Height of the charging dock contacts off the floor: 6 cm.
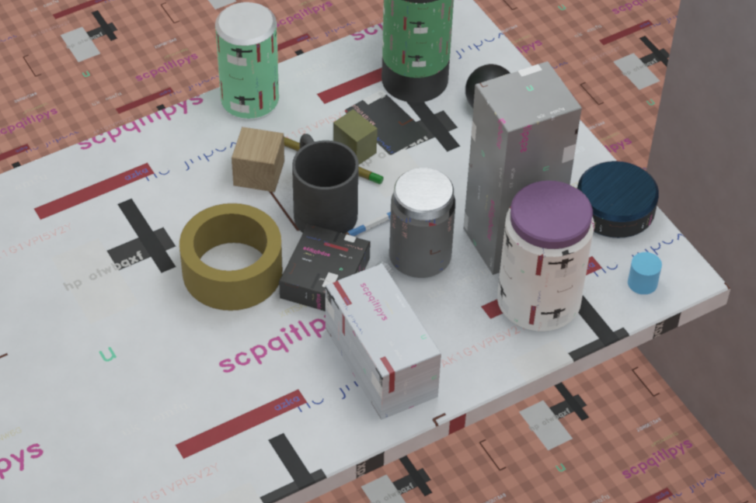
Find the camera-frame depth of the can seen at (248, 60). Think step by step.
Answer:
Physical size ≈ 13.1 cm
Edge pixels: (244, 2), (250, 118)
Size in pixels = √((250 - 244)² + (118 - 2)²) = 116 px
Focal length ≈ 1790 px
Distance = focal length × physical size / size in pixels = 1790 × 13.1 / 116 = 202.1 cm
